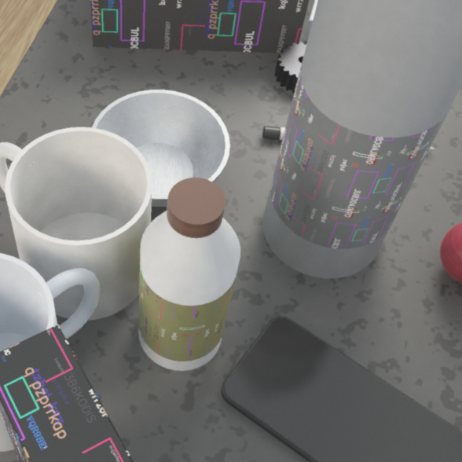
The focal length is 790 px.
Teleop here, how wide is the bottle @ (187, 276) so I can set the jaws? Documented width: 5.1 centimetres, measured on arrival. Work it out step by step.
True size = 5.1 cm (as stated)
There's nothing to calculate: the width is 5.1 cm.
